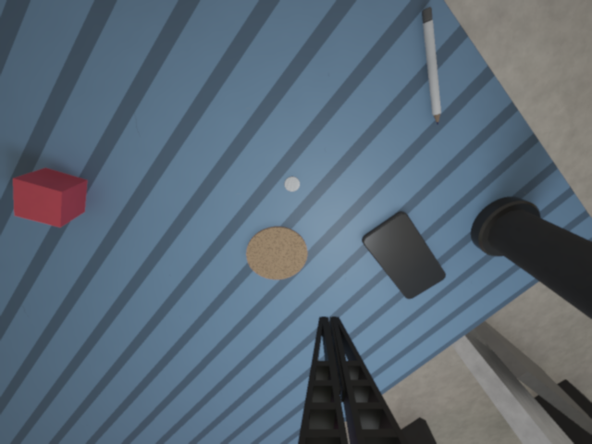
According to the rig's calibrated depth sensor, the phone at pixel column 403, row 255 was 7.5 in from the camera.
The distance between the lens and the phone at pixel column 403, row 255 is 7.5 in.
